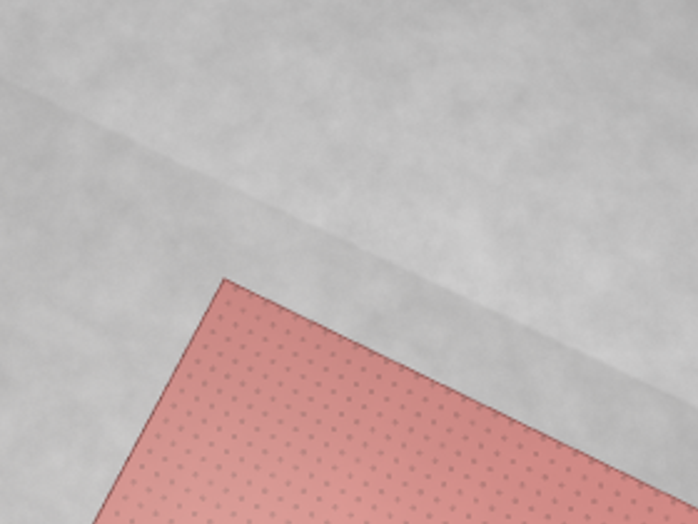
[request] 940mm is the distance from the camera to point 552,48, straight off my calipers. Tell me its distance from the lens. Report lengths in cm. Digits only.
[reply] 94
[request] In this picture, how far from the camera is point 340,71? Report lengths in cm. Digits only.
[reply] 90.5
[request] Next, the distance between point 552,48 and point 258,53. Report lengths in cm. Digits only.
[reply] 31.9
